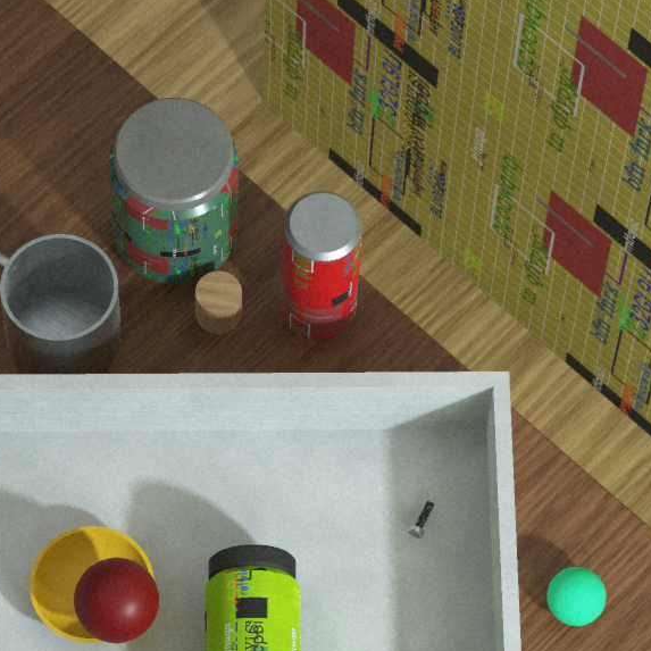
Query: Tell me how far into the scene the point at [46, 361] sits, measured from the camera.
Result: ~2.58 meters
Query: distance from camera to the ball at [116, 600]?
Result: ~2.48 meters
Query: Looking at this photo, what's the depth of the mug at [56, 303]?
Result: ~2.65 meters
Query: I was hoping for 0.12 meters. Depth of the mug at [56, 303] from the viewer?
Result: ~2.65 meters
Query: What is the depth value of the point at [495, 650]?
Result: ~2.54 meters
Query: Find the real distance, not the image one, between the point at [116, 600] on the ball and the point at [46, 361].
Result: ~0.2 meters
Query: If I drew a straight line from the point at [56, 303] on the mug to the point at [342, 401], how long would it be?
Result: ~0.23 meters
